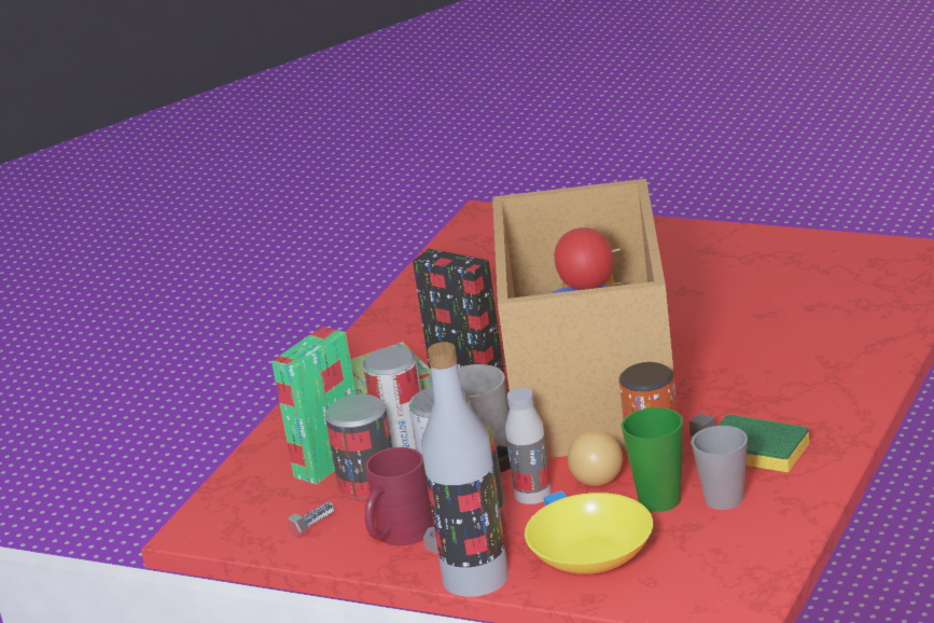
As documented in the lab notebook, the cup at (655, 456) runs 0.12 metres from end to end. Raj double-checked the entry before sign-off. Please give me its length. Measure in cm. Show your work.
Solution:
Physical size = 12.0 cm (as stated)
So the length is 12.0 cm.
